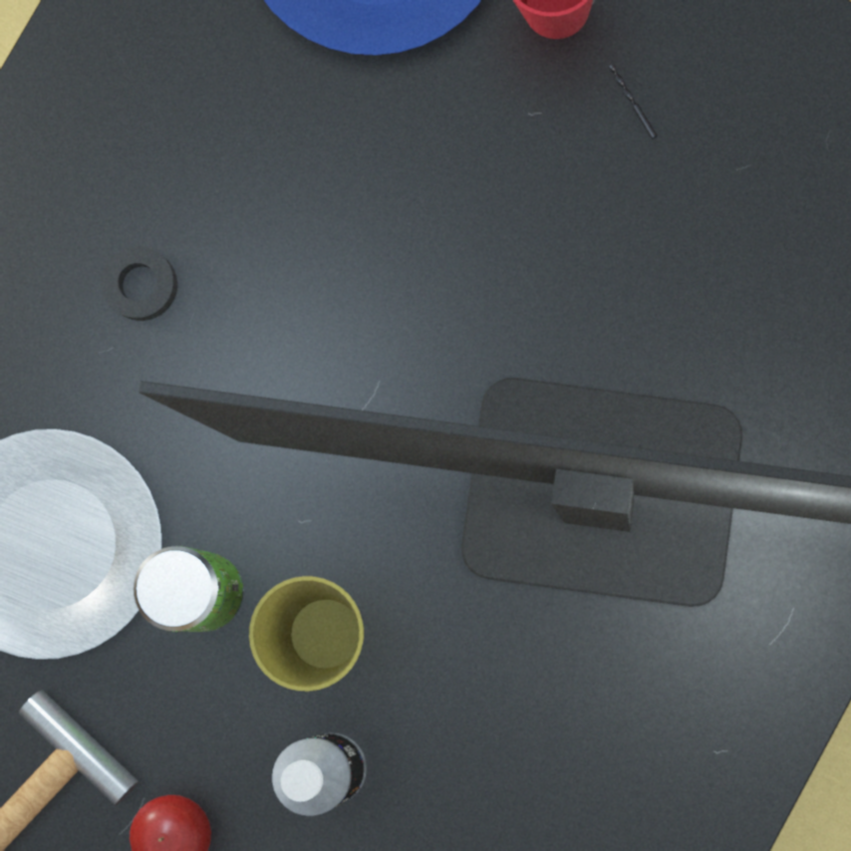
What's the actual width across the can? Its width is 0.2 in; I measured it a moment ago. That 0.2 in doesn't fit this picture. I'd estimate 0.2 ft.
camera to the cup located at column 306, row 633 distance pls Around 6.1 ft
